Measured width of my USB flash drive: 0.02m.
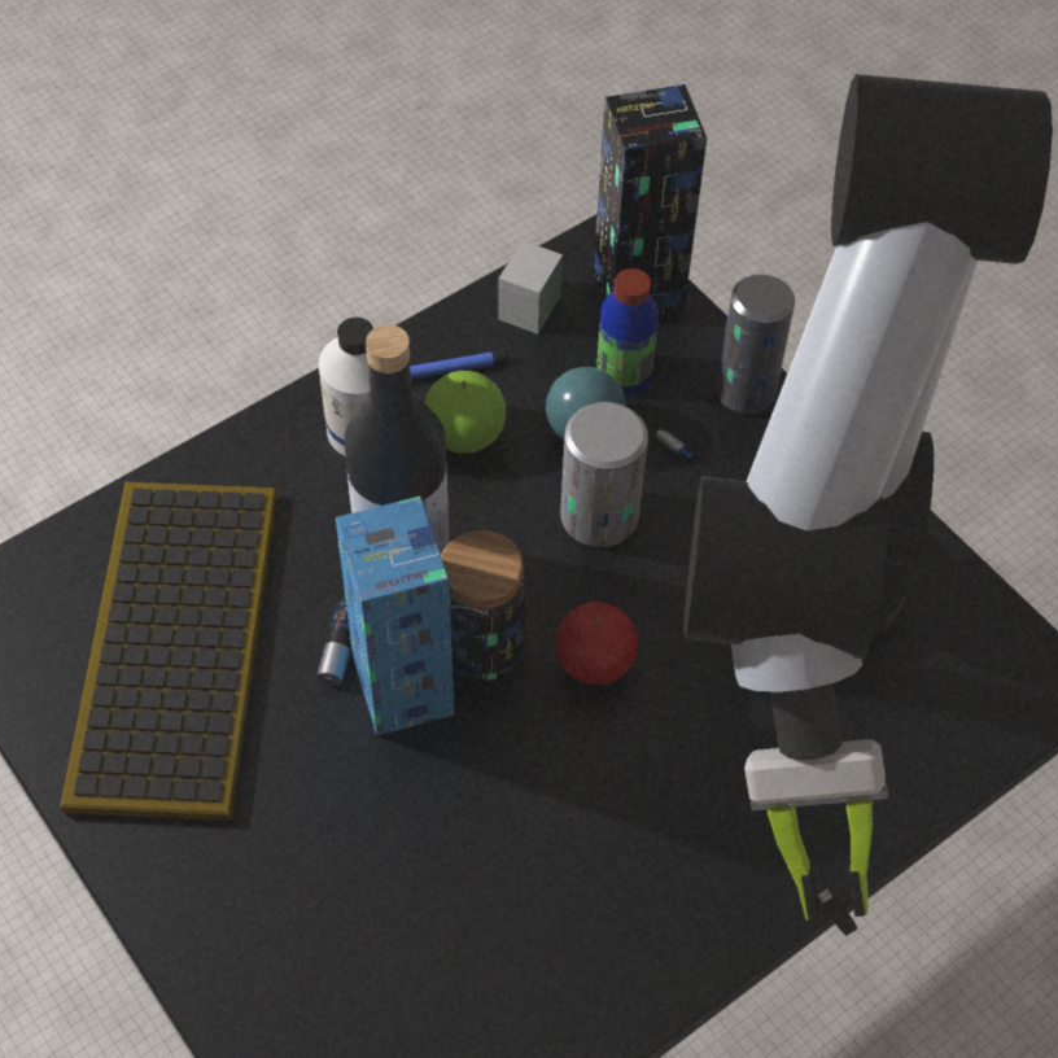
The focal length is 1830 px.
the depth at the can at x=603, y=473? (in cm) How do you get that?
True size ~ 6.3 cm
Opposite edges: (563, 470), (642, 479)
Apparent size = sqrt((642 - 563)**2 + (479 - 470)**2) = 80 px
Depth = focal length * true size / apparent size = 1830 * 6.3 / 80 = 144.1 cm
